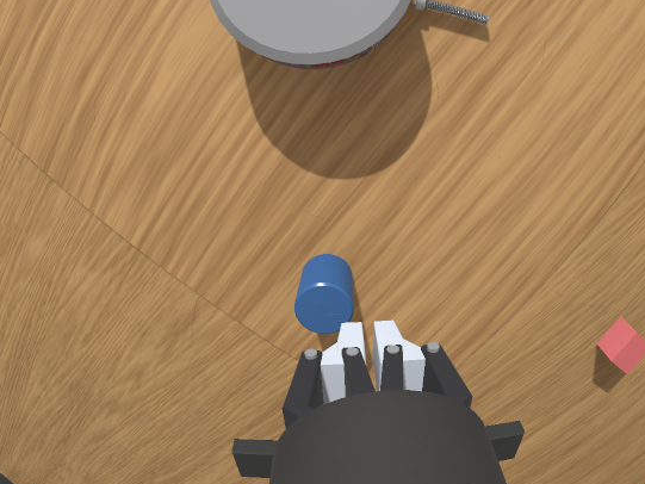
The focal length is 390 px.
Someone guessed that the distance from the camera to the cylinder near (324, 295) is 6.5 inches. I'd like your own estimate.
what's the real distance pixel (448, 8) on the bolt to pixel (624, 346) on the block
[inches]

around 8.9 inches

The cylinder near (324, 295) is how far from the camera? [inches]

around 6.8 inches

